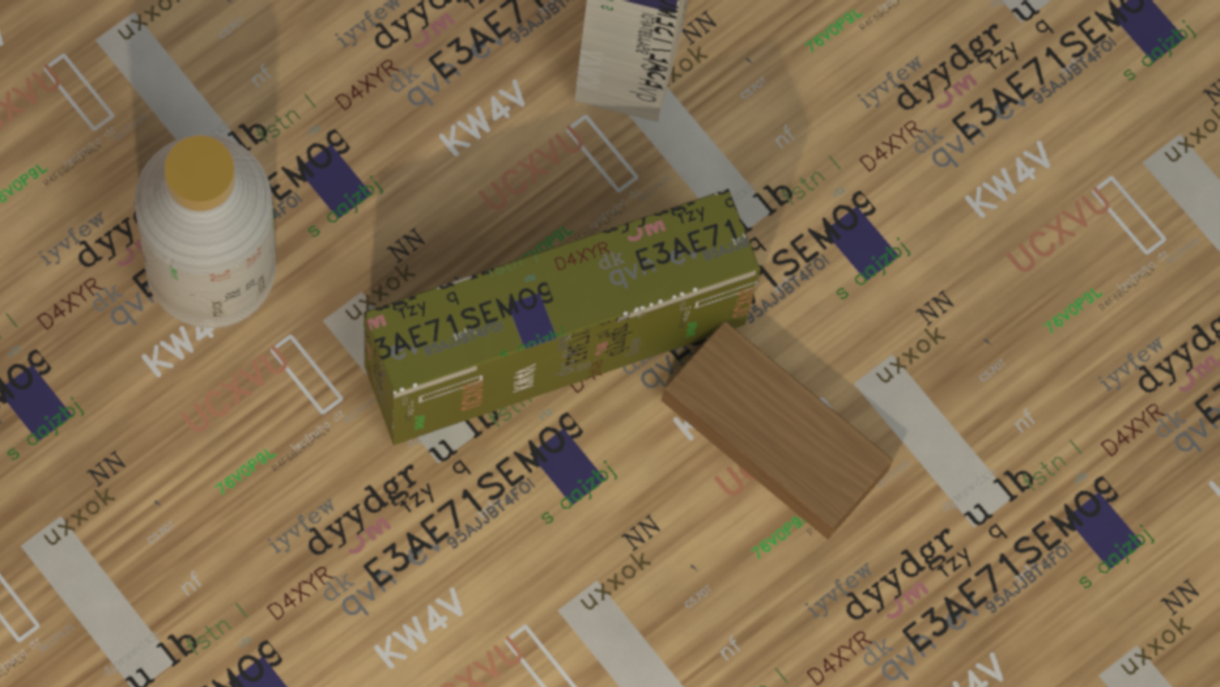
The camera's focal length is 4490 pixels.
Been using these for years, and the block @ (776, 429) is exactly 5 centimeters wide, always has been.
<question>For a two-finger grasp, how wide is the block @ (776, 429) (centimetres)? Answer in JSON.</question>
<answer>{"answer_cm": 5}</answer>
